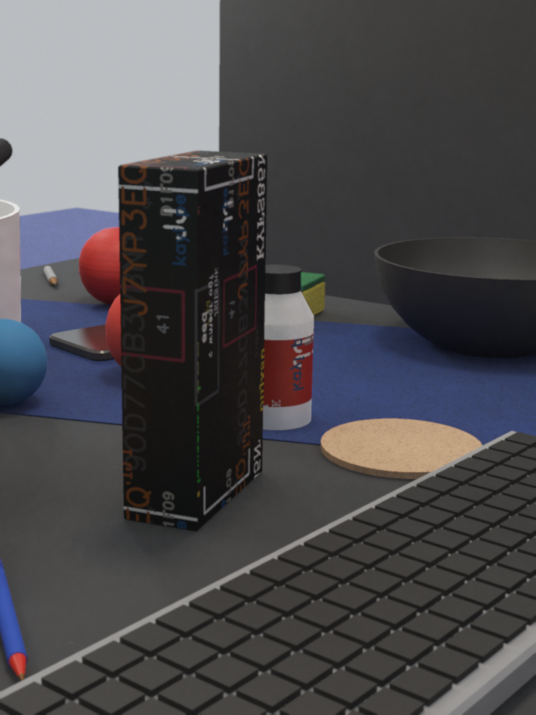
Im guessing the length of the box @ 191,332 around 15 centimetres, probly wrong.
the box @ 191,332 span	19.3 centimetres
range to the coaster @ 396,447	68.8 centimetres
